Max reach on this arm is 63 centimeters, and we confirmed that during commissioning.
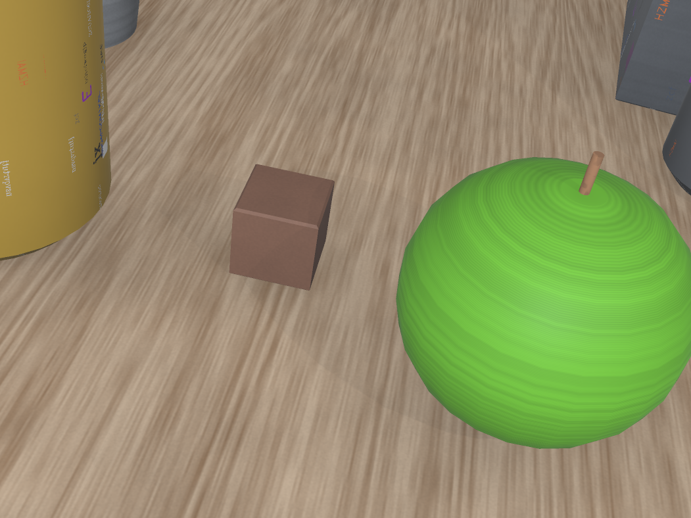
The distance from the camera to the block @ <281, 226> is 24.3 centimeters.
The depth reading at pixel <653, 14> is 35.2 centimeters.
